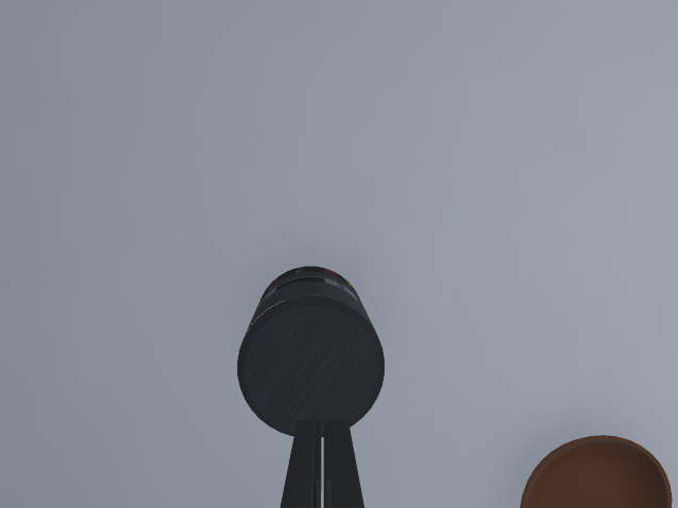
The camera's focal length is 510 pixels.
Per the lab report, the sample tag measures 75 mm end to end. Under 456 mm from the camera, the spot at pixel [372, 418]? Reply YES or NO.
YES

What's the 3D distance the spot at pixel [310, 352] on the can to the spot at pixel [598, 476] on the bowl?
271 mm

